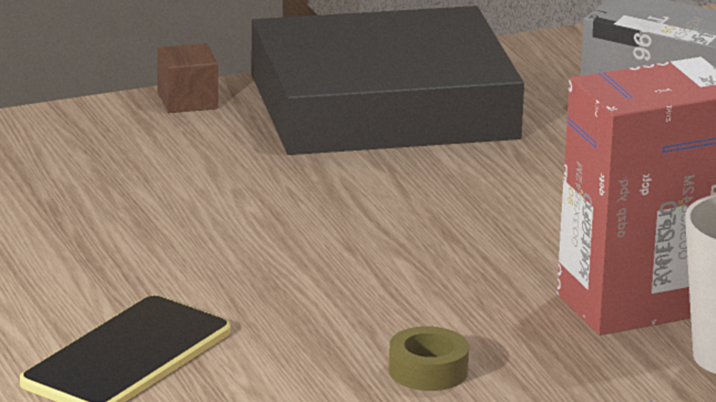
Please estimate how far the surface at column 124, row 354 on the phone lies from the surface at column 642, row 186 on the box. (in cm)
35cm.

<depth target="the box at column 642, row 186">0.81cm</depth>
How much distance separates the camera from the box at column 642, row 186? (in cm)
That 0.81cm doesn't fit this picture. I'd estimate 230cm.

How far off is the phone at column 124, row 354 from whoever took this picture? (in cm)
228cm.

